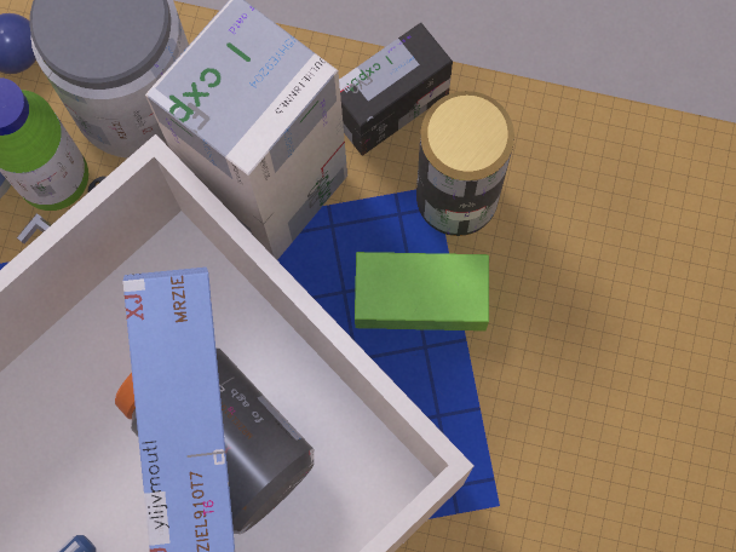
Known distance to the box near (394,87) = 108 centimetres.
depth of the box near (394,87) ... 108 centimetres
